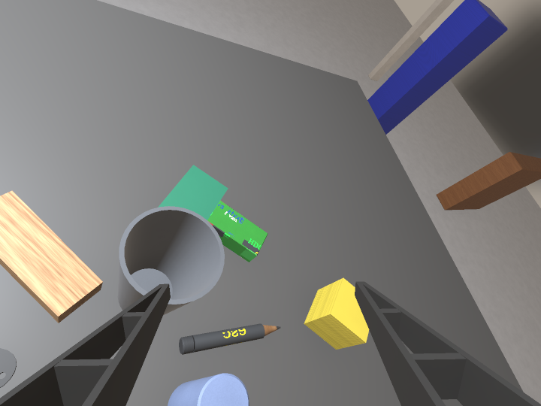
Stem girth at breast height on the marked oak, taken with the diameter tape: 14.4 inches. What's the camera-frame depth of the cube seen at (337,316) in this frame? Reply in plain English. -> Roughly 12.4 inches from the viewpoint.
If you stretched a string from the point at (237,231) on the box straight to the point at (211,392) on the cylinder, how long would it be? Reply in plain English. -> Straight line: 6.5 inches.
